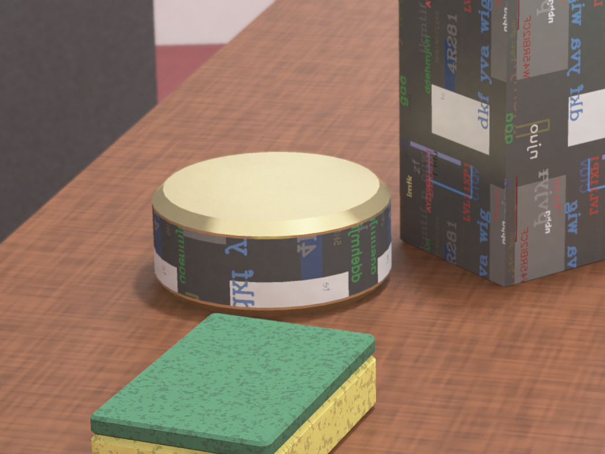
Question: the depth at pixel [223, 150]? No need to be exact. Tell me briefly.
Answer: Close to 104 centimetres.

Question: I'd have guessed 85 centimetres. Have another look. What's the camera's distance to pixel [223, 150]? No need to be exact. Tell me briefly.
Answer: Approximately 104 centimetres.

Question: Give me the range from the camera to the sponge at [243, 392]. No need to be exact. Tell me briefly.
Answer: Depth: 74 centimetres.

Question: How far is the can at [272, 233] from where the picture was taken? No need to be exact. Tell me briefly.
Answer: The depth is 85 centimetres.

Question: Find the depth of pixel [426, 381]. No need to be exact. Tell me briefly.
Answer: I'd say 81 centimetres.

